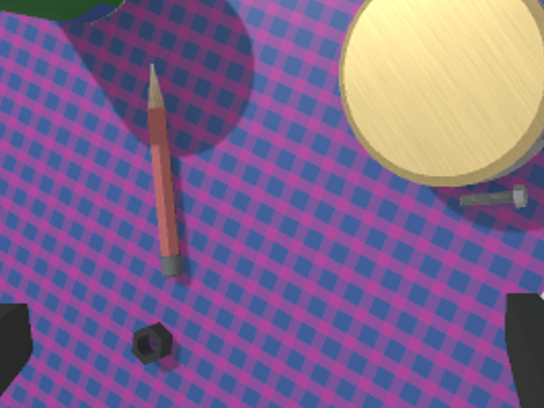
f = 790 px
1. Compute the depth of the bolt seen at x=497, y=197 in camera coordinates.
About 0.302m
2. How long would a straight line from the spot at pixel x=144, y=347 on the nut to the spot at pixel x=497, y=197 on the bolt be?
About 0.185m
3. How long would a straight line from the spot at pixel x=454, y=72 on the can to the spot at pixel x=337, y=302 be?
About 0.119m
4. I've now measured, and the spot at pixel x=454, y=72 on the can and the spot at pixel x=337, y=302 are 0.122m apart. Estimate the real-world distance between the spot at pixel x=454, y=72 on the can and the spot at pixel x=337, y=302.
0.122m
